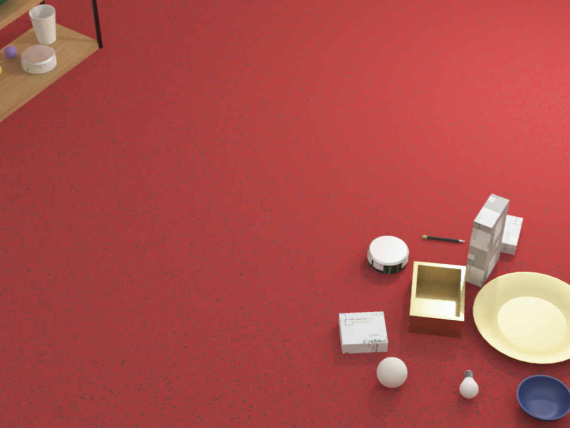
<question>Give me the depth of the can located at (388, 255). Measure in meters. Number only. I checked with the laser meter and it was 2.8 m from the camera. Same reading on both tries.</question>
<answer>2.8</answer>
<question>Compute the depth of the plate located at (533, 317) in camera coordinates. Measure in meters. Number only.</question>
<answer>2.7</answer>
